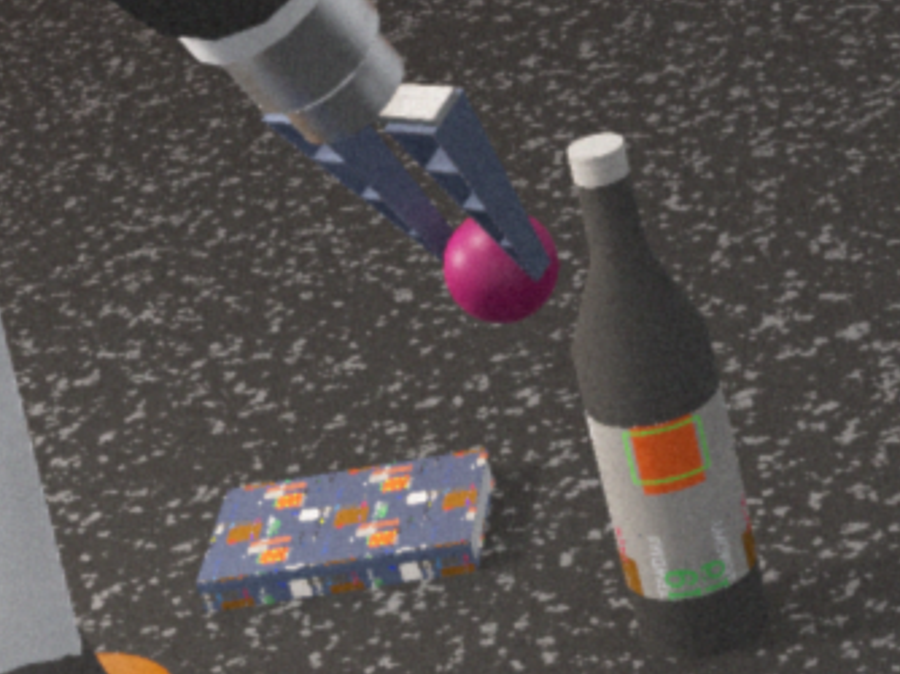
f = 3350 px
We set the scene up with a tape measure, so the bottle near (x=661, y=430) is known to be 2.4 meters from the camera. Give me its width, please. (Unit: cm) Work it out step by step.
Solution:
Distance ≈ 240.0 cm, as given
Edge pixels: (585, 411), (719, 381)
Size in the image = √((719 − 585)² + (411 − 381)²) = 137 px
Real size = distance × size in the image / focal length = 240.0 × 137 / 3350 = 9.8 cm
